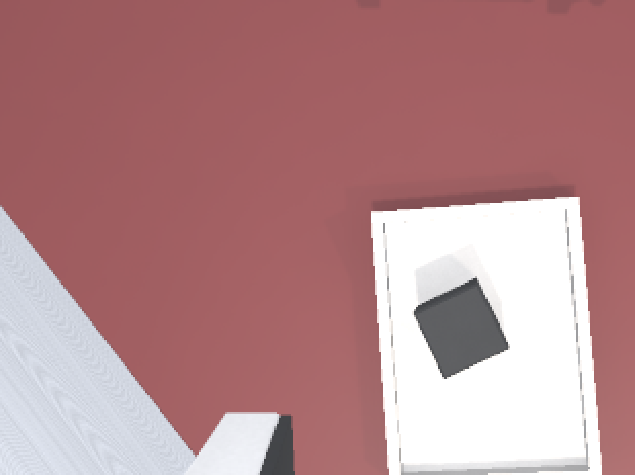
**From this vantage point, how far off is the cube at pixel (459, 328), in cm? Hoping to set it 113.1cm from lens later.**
30.1

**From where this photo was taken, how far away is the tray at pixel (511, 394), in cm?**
32.9

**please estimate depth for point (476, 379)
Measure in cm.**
33.4

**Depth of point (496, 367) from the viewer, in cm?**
33.1

